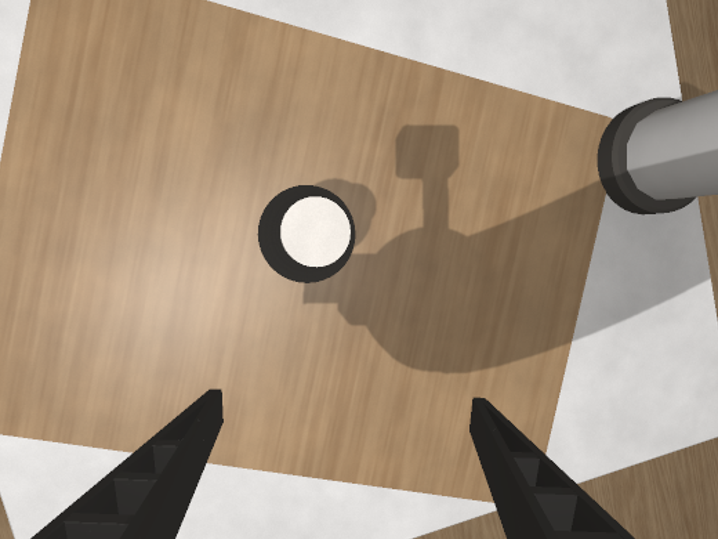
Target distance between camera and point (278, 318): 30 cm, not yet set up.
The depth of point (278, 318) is 35.8 cm.
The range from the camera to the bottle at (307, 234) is 20.6 cm.
